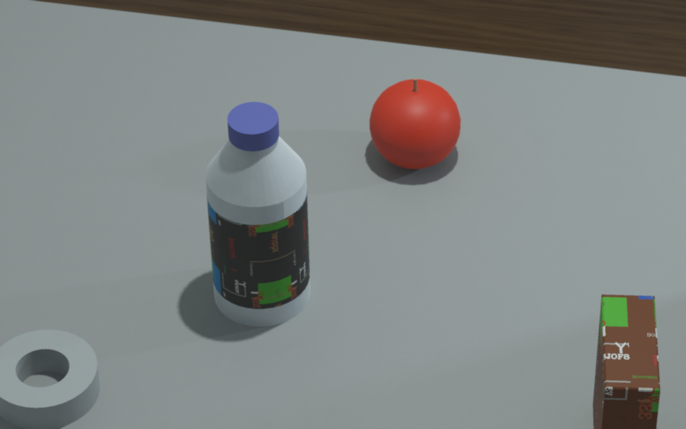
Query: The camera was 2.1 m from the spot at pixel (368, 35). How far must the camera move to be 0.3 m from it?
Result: 1.8 m
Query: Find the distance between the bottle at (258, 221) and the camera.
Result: approx. 1 m
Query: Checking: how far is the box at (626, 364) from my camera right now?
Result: approx. 1 m
